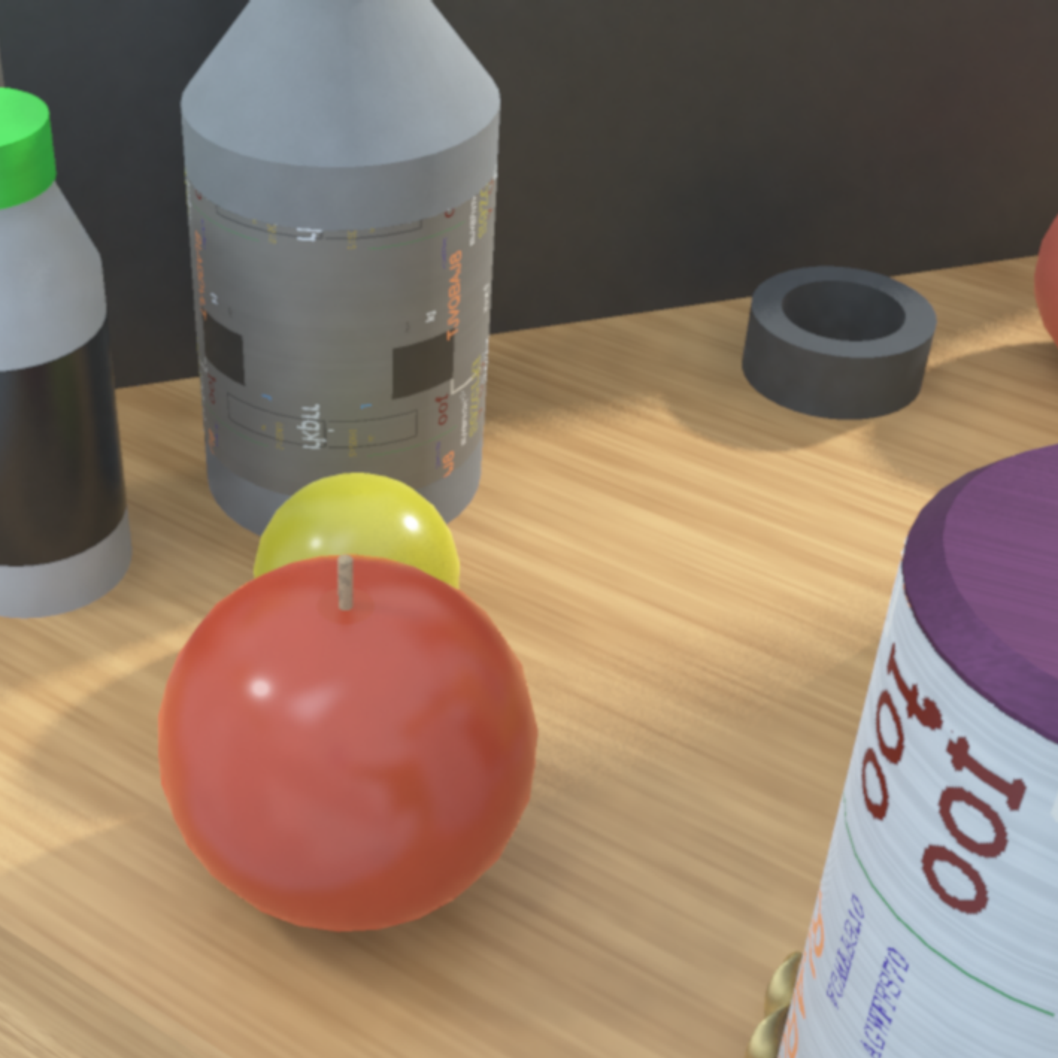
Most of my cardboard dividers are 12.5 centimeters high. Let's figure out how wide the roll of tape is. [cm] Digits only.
4.6

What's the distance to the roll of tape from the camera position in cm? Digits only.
44.4

